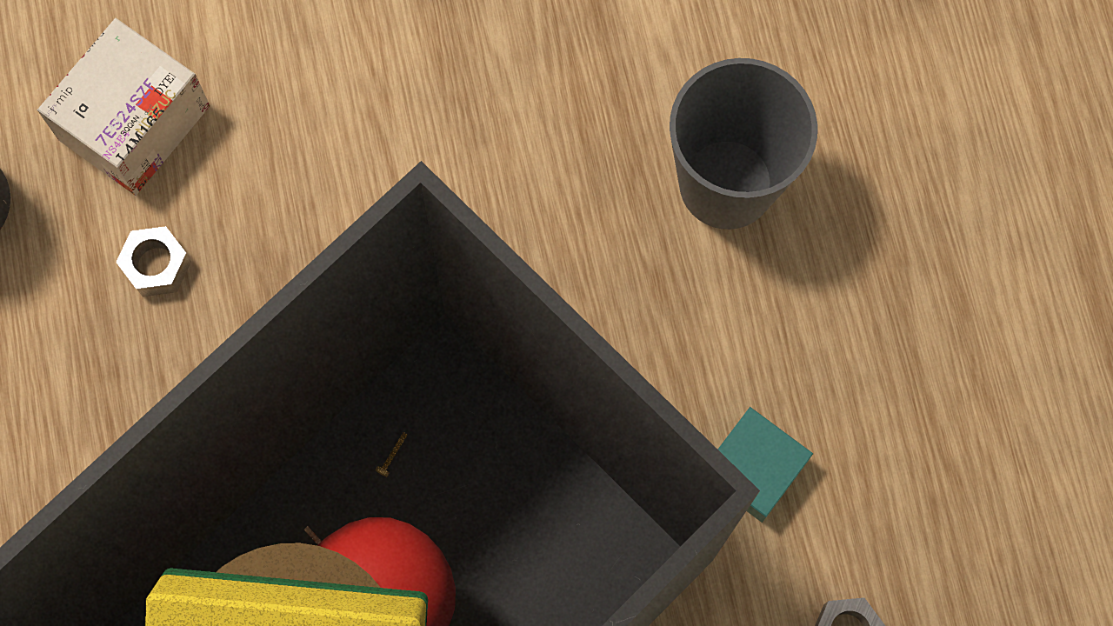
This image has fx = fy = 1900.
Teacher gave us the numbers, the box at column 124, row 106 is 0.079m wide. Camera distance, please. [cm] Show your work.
Real size = 7.9 cm (from the question)
Edge pixels: (76, 65), (175, 147)
Apparent size = sqrt((175 - 76)**2 + (147 - 65)**2) = 129 px
Distance from the camera = focal length * real size / apparent size = 1900 * 7.9 / 129 = 116.4 cm
